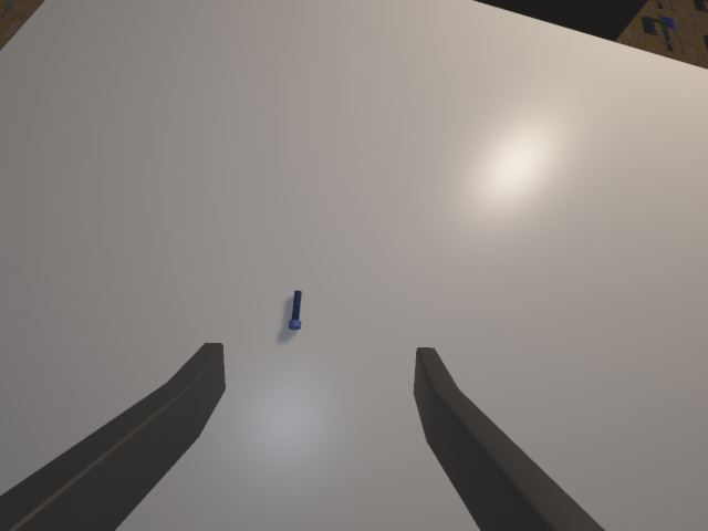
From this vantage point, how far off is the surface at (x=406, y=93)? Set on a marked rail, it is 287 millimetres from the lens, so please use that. 287 millimetres
